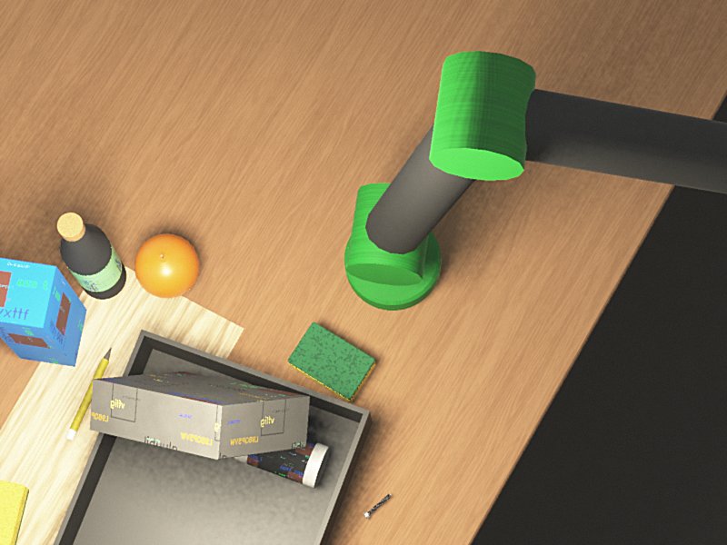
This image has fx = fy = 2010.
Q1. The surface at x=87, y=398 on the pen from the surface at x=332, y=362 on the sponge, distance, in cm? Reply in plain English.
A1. Straight-line distance, the surface at x=87, y=398 on the pen to the surface at x=332, y=362 on the sponge: 31 centimeters.

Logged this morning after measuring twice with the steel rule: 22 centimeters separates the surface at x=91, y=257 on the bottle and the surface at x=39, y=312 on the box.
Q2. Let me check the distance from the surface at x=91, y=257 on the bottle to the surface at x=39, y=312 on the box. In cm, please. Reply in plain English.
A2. A string stretched from the surface at x=91, y=257 on the bottle to the surface at x=39, y=312 on the box would measure 22 centimeters.

